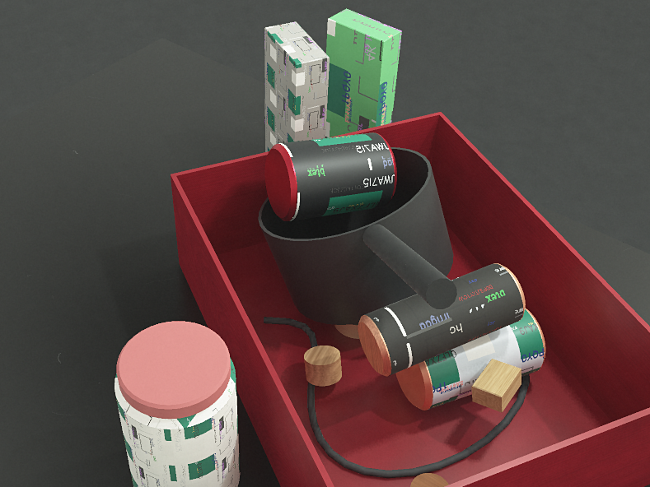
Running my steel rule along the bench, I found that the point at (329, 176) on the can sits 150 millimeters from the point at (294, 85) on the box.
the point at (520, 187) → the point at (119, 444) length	1981 millimeters
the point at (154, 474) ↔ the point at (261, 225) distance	262 millimeters
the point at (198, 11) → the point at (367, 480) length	2845 millimeters
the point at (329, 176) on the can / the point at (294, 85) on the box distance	150 millimeters
